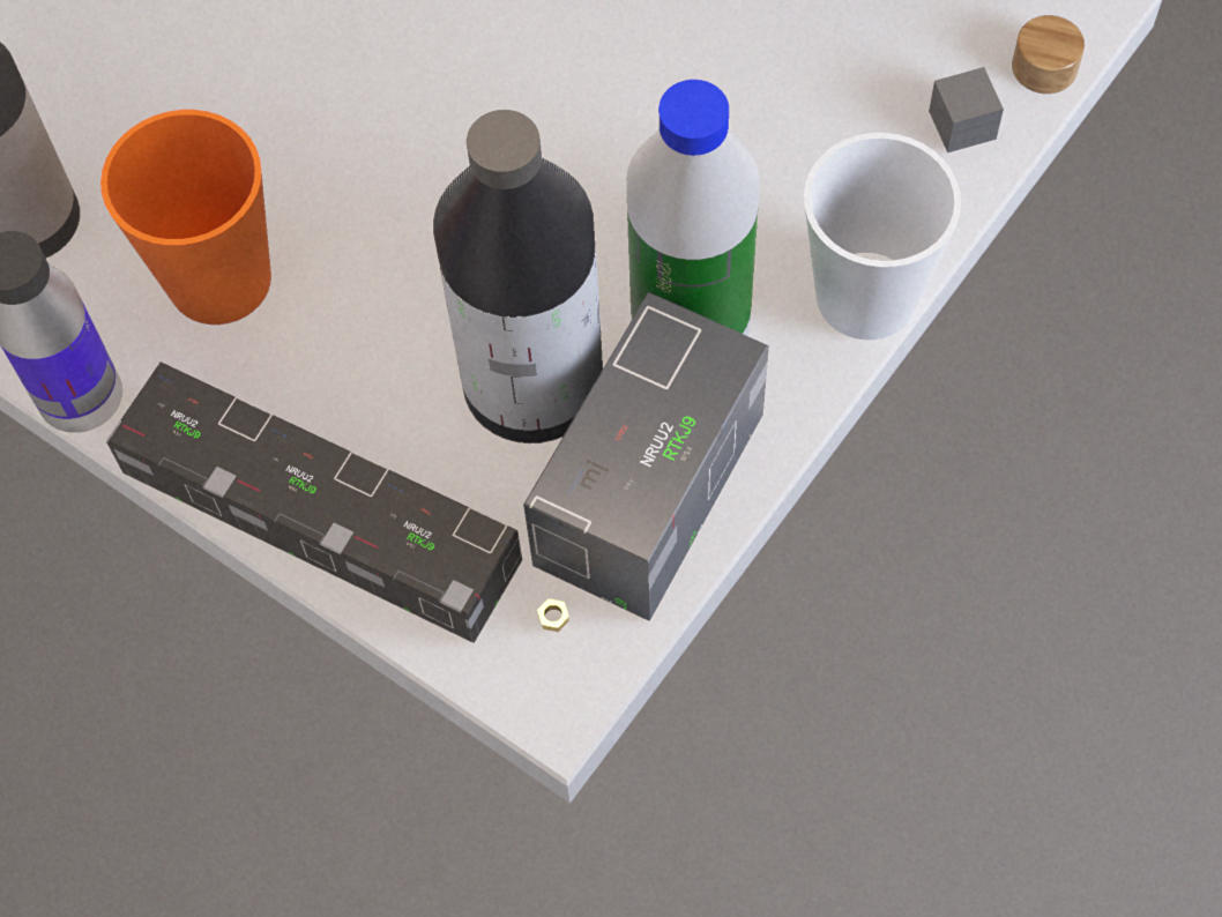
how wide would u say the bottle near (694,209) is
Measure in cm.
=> 5.8 centimetres.
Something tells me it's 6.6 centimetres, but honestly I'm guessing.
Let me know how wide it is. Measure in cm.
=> 5.8 centimetres.
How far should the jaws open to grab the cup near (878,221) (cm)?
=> 7 centimetres.
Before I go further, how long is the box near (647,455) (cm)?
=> 13.8 centimetres.
